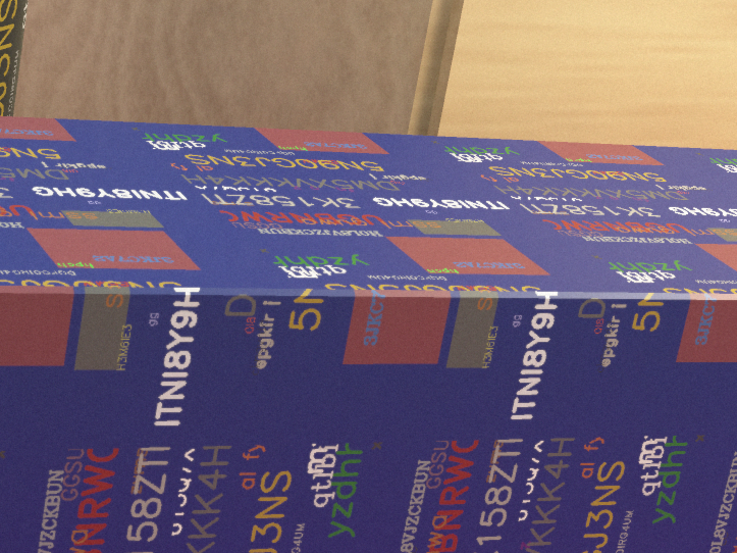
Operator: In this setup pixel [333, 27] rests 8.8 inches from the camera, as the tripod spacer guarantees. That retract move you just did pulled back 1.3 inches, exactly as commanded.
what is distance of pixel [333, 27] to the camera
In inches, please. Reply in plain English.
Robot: Relative to the camera, pixel [333, 27] sits at a depth of 8.8 inches.
